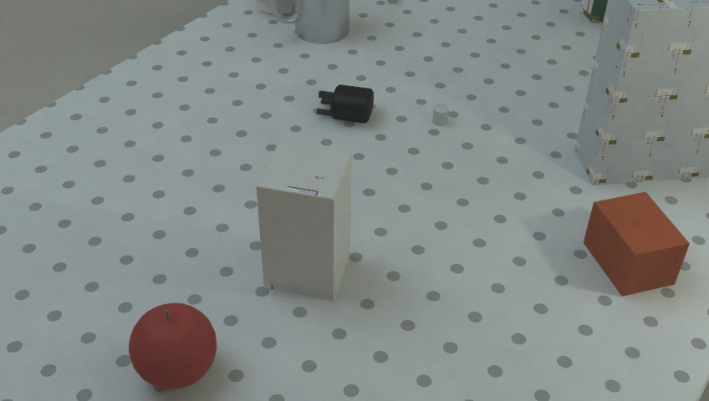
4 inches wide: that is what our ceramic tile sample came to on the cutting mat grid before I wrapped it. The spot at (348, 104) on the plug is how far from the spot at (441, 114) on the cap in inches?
Approximately 4.3 inches

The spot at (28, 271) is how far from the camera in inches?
Approximately 33.2 inches

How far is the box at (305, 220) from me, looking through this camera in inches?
Approximately 29.9 inches

